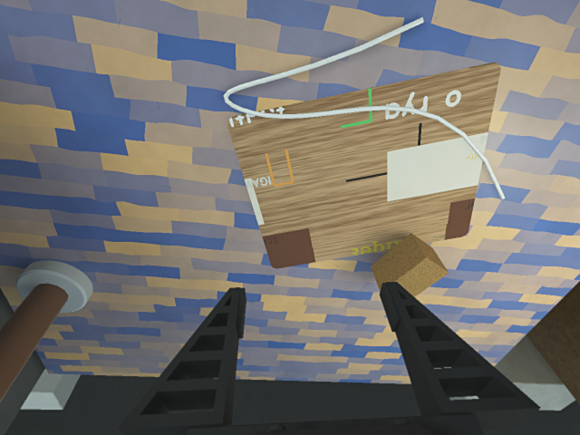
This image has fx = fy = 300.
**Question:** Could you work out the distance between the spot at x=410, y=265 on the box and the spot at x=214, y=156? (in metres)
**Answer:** 0.28 m.

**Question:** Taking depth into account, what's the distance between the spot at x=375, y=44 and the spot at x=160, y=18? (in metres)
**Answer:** 0.196 m.

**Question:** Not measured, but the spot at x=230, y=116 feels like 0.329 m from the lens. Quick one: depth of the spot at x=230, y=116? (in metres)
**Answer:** 0.319 m.

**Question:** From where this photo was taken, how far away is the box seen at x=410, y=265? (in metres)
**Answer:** 0.394 m.

